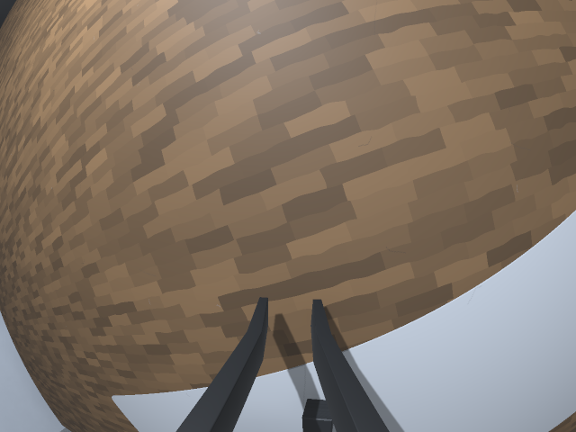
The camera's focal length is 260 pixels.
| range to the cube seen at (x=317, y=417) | 0.124 m |
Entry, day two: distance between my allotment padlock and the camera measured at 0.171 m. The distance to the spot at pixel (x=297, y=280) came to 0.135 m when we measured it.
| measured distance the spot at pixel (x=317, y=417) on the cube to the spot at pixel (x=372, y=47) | 0.209 m |
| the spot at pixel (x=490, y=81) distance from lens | 0.097 m |
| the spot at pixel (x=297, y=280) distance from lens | 0.135 m |
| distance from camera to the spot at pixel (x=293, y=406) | 0.146 m |
